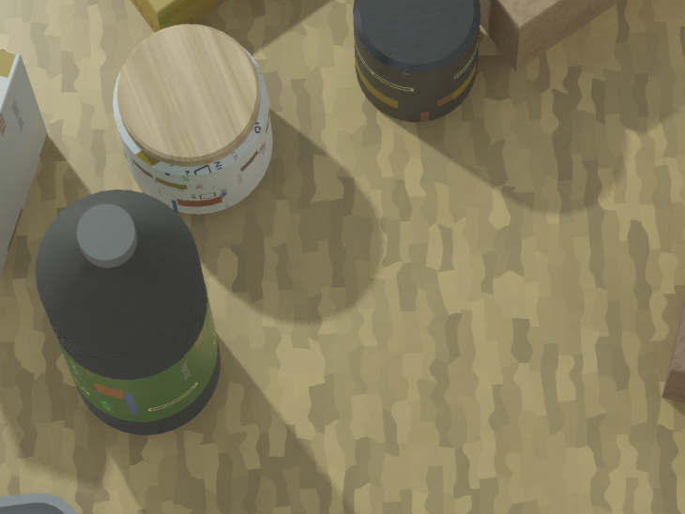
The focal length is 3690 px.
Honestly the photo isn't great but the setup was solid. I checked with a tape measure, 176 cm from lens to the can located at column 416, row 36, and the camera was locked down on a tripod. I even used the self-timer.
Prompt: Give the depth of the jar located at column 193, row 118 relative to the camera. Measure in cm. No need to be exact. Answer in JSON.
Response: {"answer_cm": 175}

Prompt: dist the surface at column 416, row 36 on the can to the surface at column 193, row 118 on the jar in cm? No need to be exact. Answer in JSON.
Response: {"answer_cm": 11}

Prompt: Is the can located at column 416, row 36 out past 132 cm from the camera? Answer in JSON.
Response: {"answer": true}

